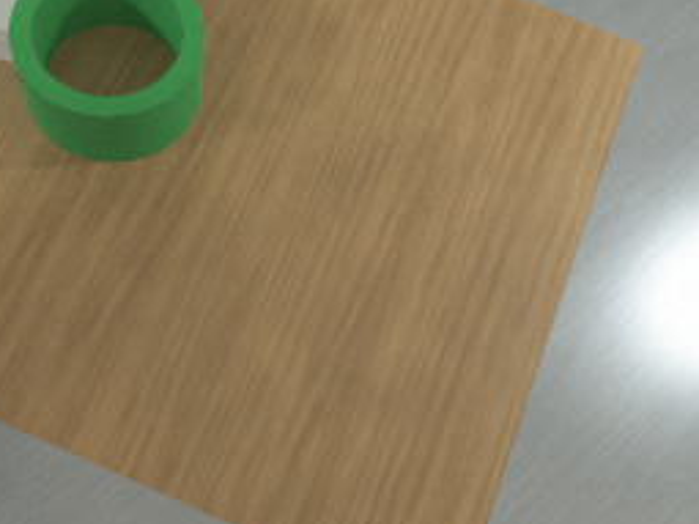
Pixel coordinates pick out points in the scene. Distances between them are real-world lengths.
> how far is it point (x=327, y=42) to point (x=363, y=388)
Around 8 inches
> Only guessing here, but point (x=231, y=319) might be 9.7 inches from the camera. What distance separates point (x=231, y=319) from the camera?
Around 18.2 inches
